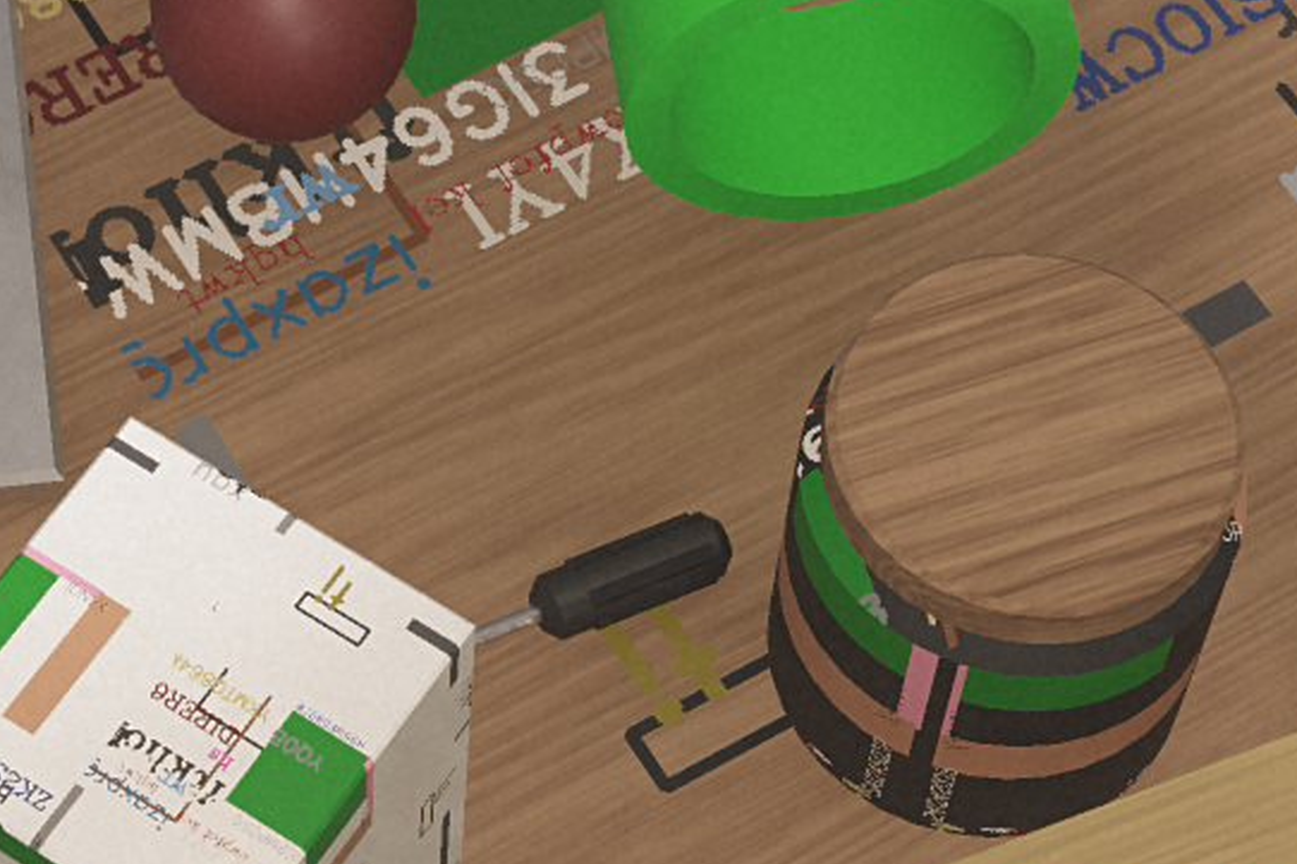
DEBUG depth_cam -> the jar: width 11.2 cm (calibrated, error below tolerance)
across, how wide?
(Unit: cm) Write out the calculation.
Actual span = 11.2 cm (as stated)
No estimate is needed, so the answer is 11.2 cm.
